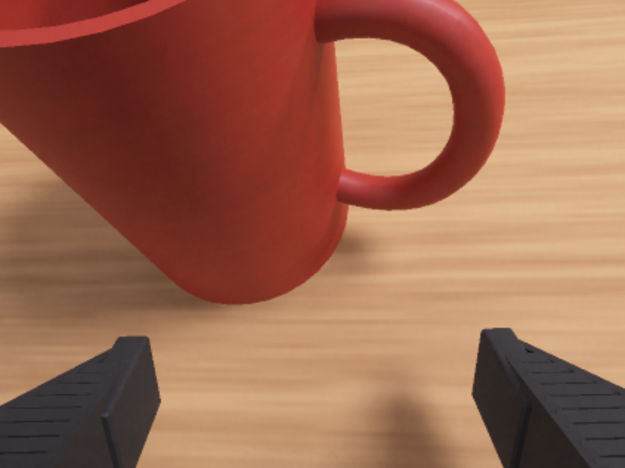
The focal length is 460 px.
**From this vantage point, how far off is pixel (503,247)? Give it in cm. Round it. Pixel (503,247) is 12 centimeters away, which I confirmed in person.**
It's 12 centimeters.

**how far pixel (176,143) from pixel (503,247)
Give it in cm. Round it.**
I get 9 centimeters.

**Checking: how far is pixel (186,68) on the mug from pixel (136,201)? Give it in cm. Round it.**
It comes to 3 centimeters.

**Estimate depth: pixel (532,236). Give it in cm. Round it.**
12 centimeters.

